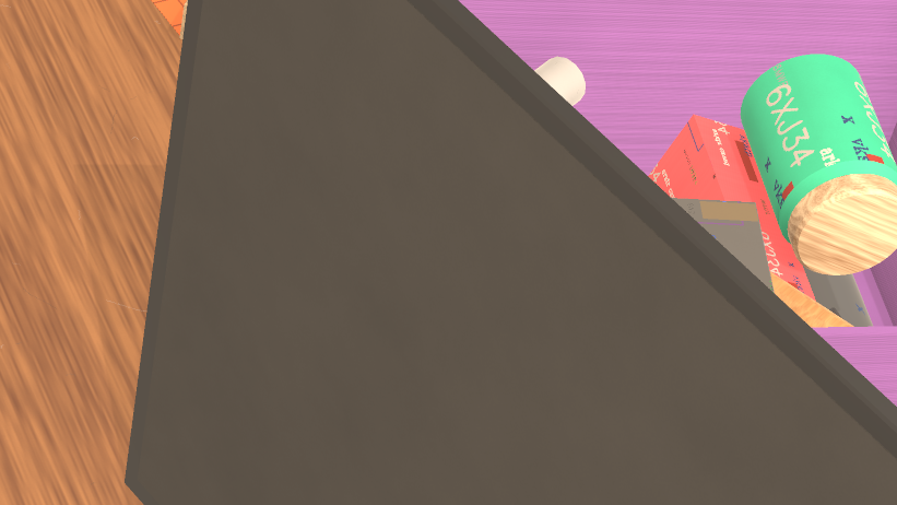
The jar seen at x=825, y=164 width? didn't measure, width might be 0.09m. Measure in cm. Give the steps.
Distance ≈ 144.9 cm
Opposite edges: (766, 188), (885, 141)
Span in pixels = √((885 − 766)² + (188 − 141)²) = 128 px
Focal length ≈ 2820 px
Actual span = distance × span in pixels / focal length = 144.9 × 128 / 2820 = 6.6 cm
